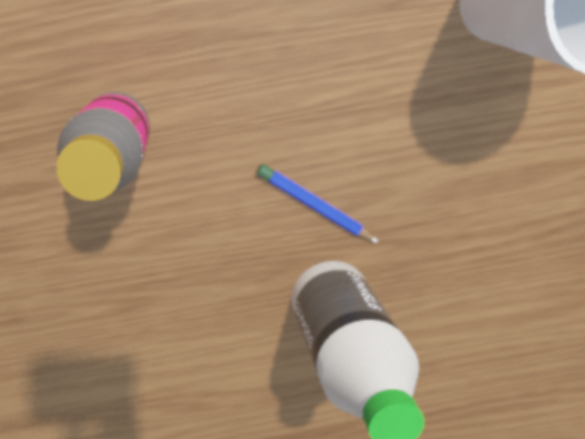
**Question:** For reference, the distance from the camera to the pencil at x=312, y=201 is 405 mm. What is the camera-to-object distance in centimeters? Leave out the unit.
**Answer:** 40.5

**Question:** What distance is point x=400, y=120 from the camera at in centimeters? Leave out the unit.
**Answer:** 40.6

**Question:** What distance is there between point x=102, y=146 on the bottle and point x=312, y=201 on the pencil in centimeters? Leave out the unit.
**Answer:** 18.1

